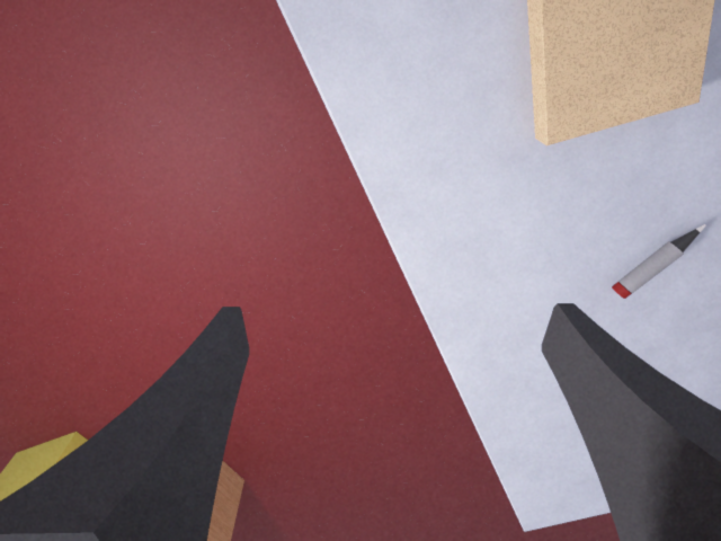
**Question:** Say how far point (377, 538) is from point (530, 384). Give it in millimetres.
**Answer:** about 2094mm

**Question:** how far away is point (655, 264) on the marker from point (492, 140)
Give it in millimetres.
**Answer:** about 198mm

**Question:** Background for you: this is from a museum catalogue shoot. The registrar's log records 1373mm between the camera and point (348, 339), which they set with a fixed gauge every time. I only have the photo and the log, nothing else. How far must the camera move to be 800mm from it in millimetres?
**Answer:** 573mm

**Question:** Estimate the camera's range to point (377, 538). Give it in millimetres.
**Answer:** about 2128mm

